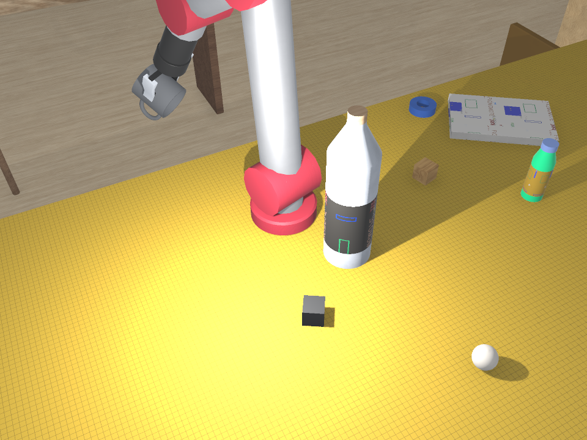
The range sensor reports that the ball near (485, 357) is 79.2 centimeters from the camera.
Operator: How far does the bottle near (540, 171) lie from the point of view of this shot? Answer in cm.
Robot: That's 101.2 centimeters.
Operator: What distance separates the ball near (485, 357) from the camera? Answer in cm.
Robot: The depth is 79.2 centimeters.
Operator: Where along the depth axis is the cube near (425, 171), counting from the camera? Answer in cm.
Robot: The depth is 107.7 centimeters.
